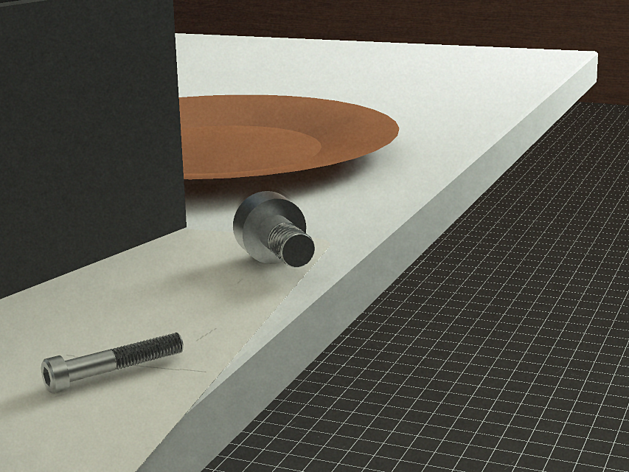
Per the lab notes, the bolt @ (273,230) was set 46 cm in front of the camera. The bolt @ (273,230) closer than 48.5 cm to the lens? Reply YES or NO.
YES
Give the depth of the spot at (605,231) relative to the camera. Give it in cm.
227.7 cm from the camera.
